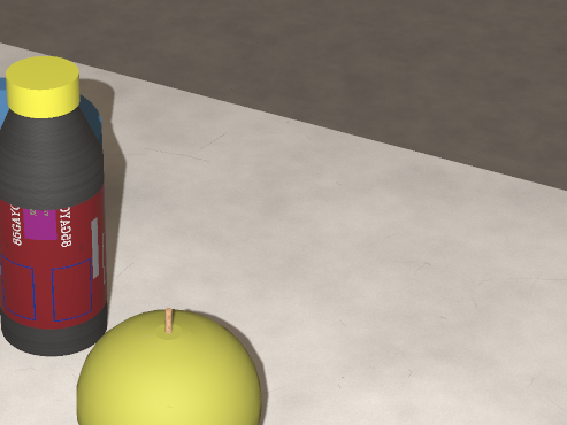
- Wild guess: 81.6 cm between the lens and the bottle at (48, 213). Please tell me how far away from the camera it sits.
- 64.8 cm
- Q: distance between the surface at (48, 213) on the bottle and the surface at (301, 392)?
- 13.2 cm
